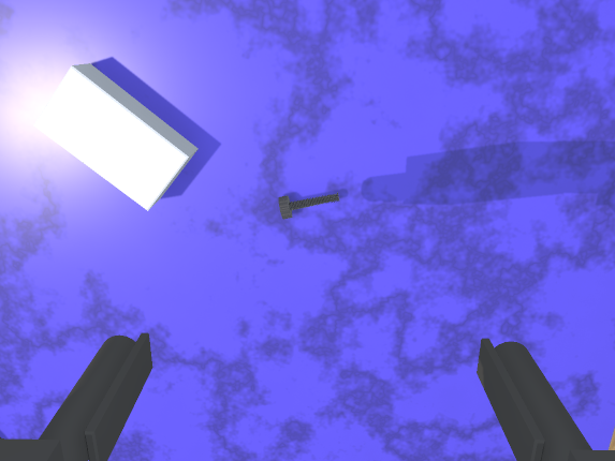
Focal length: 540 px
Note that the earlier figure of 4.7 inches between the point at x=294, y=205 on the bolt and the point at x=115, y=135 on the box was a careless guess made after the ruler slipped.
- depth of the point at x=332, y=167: 11.2 inches
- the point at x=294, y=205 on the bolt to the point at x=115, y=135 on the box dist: 3.7 inches
